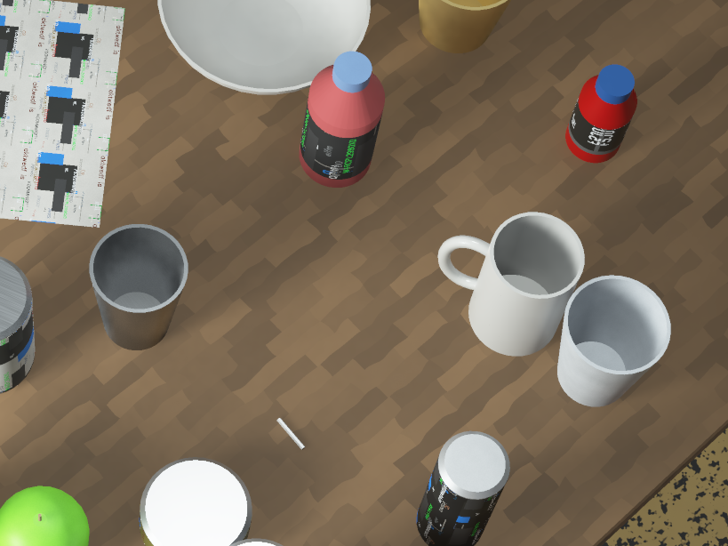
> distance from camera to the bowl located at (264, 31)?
1.97 m
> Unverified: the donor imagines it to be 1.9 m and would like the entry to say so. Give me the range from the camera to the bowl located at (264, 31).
1.97 m
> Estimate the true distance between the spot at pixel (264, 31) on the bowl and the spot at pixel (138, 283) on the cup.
0.27 m
